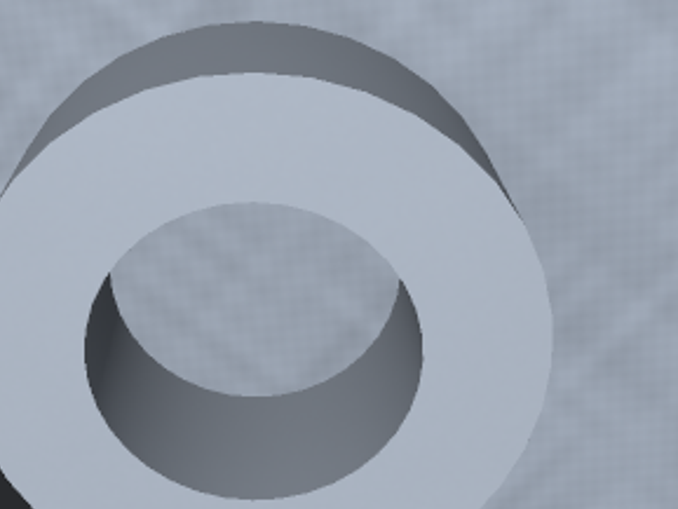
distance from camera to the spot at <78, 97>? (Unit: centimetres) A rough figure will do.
11 centimeters
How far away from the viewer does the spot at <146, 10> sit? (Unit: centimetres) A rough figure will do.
11 centimeters
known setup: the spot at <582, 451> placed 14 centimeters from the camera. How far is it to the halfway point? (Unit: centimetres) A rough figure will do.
7 centimeters
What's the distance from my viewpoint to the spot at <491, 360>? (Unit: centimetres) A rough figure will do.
11 centimeters
